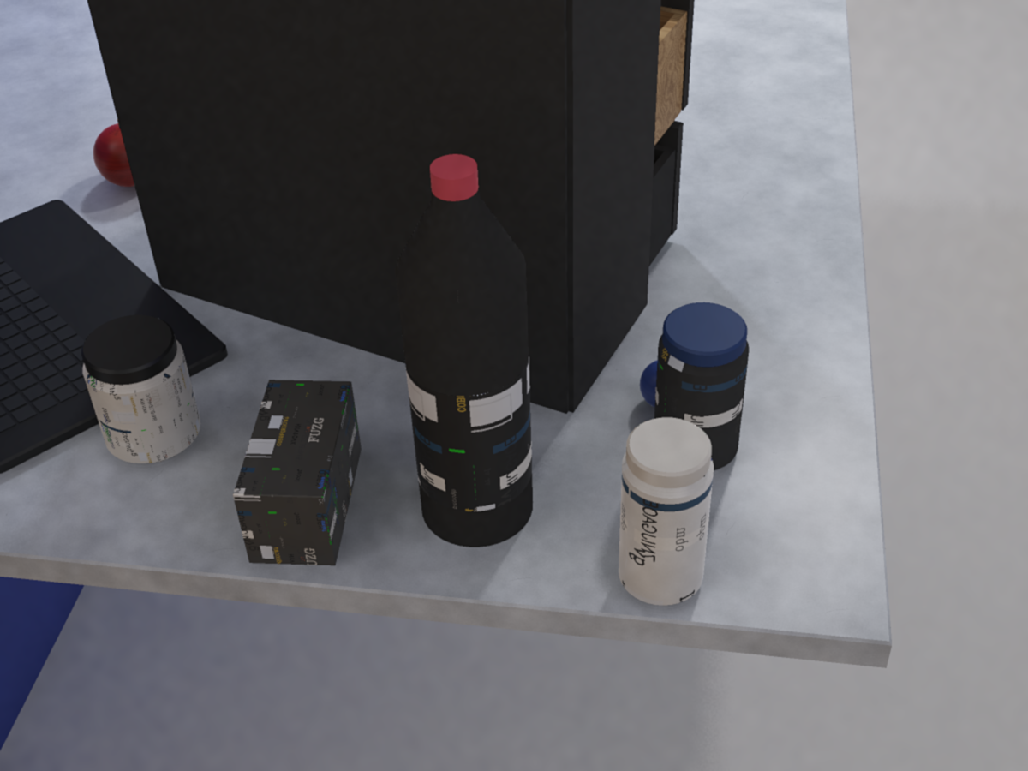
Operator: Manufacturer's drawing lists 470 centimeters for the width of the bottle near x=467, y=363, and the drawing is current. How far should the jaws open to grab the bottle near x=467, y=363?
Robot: It looks closer to 8.5 centimeters, so I'd double-check that 470 centimeters.
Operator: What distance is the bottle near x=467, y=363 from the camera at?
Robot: roughly 90 centimeters
